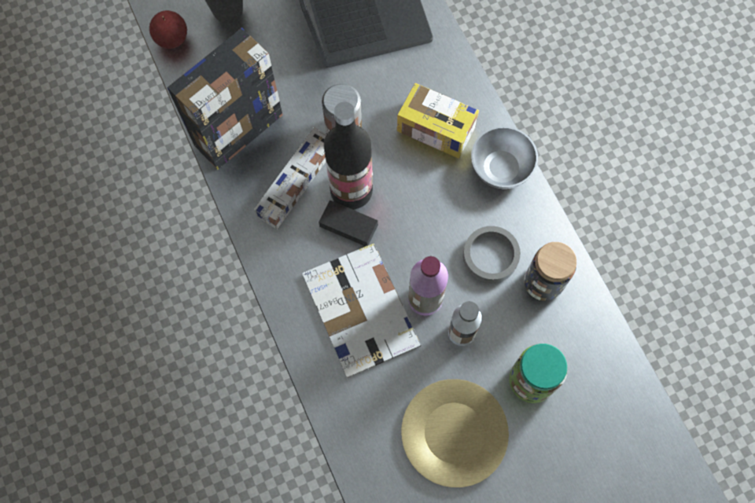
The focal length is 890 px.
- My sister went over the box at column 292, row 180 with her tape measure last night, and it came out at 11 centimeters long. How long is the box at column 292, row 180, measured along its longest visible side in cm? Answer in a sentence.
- The overall length of the box at column 292, row 180 works out to 11 centimeters.
